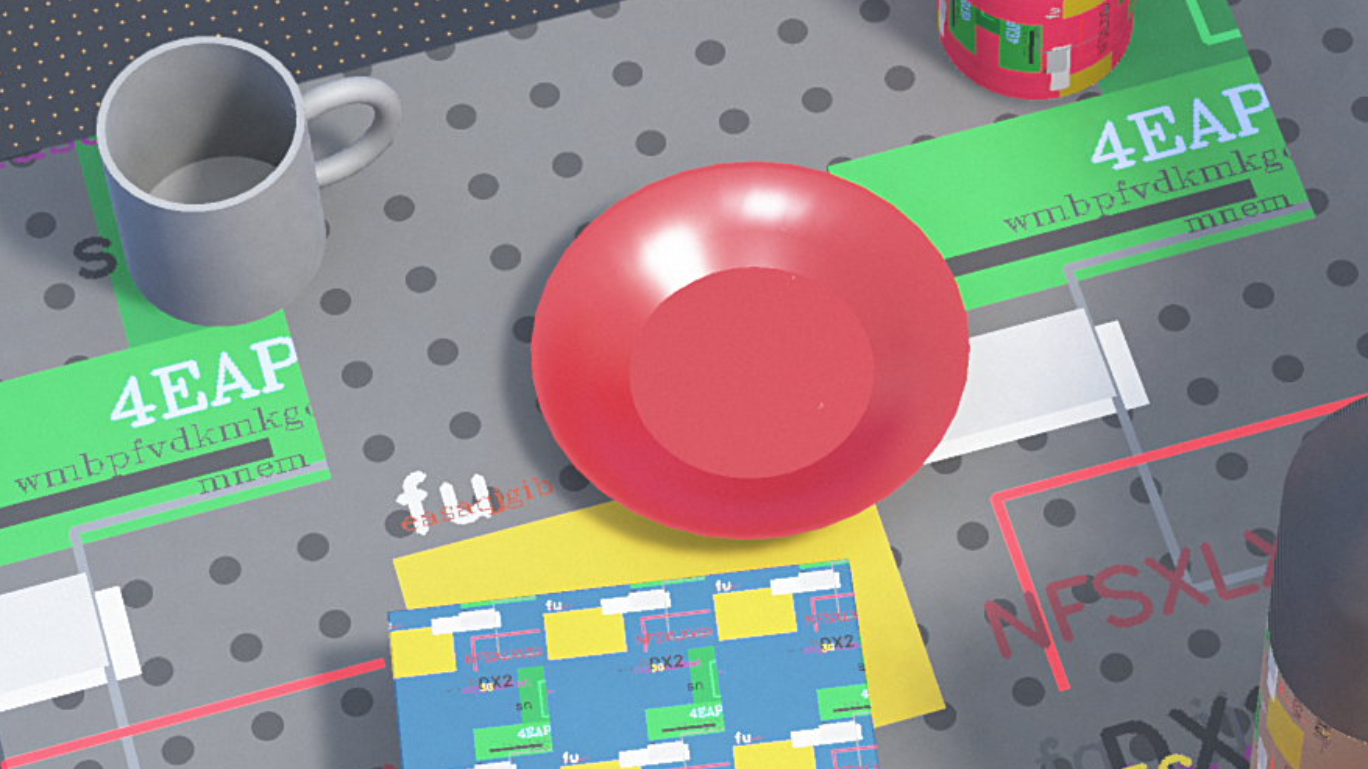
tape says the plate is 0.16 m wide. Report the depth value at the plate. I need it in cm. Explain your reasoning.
Physical size = 16.0 cm (from the question)
Edges: (532, 350), (969, 350)
Size in pixels = 969 − 532 = 437 px
Focal length ≈ 5380 px
Distance from the camera = focal length × physical size ÷ size in pixels = 5380 × 16.0 ÷ 437 = 197.0 cm
